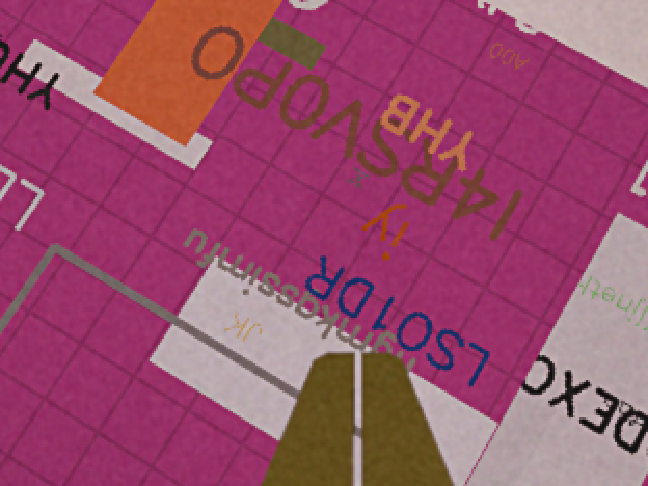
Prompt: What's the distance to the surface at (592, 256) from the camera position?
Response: 20.5 centimetres

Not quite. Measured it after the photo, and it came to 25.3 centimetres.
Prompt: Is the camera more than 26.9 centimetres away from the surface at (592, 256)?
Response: no

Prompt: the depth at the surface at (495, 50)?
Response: 26.7 centimetres

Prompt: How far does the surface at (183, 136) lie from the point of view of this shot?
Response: 26.6 centimetres

